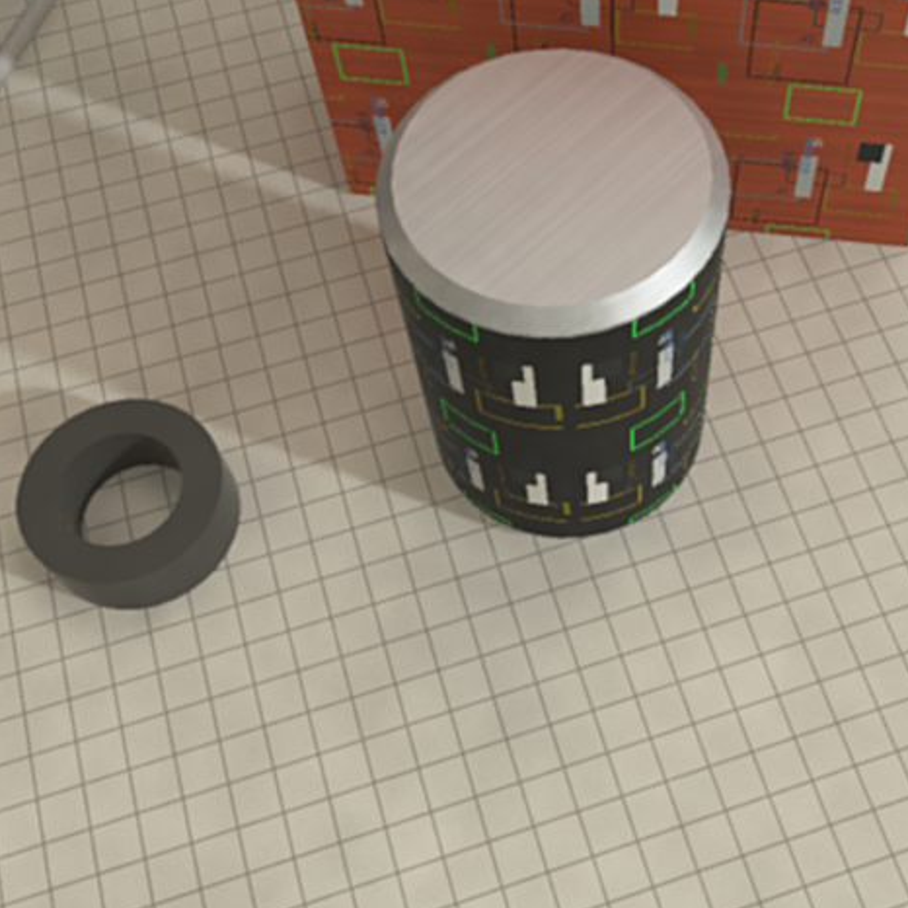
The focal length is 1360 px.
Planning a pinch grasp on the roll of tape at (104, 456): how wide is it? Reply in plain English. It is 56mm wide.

56mm

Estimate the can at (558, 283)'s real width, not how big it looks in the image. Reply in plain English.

70mm

